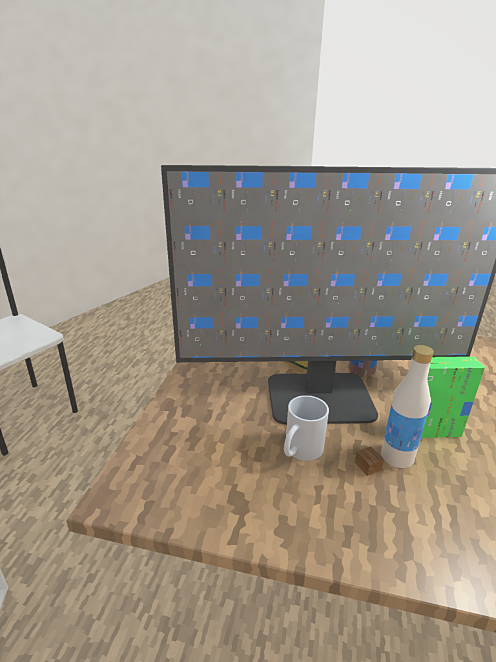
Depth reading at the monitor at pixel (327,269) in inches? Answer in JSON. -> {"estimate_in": 31.6}
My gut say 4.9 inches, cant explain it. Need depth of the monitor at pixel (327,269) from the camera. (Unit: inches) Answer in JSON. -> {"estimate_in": 31.6}
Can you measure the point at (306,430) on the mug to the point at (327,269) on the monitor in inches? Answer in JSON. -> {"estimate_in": 11.6}
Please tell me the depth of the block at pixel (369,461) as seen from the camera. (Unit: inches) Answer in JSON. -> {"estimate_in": 29.8}
